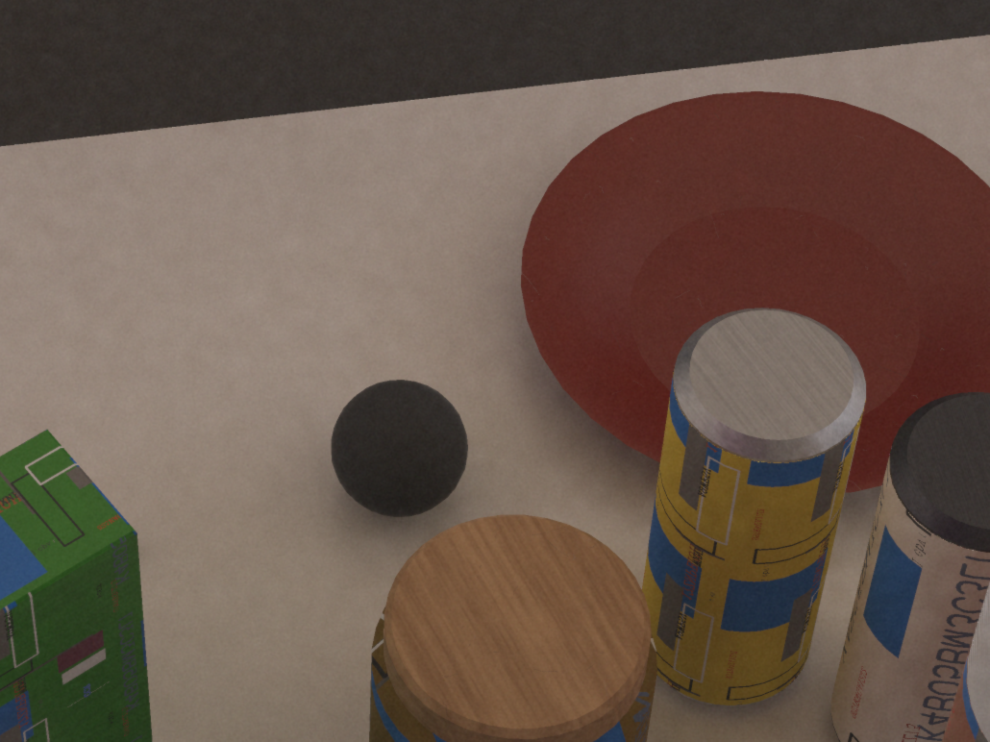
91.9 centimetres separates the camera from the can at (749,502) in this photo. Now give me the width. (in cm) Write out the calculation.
Distance from the camera = 91.9 cm, as given
Opposite edges: (656, 487), (836, 527)
Span in the image = sqrt((836 - 656)**2 + (527 - 487)**2) = 184 px
Focal length ~ 3240 px
Physical span = distance from the camera * span in the image / focal length = 91.9 * 184 / 3240 = 5.2 cm
